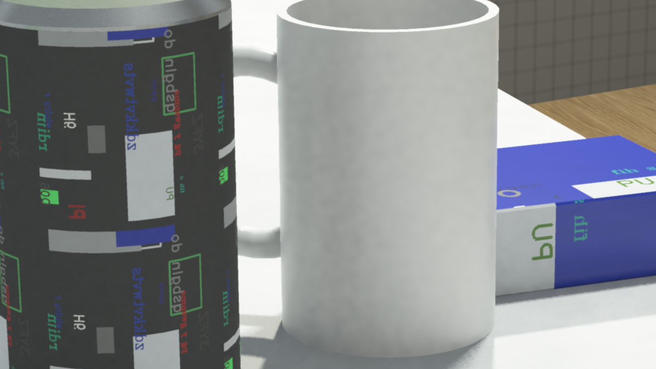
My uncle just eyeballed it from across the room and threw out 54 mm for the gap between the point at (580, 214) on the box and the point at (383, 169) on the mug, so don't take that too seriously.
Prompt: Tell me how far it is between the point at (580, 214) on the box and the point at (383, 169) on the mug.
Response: 97 mm

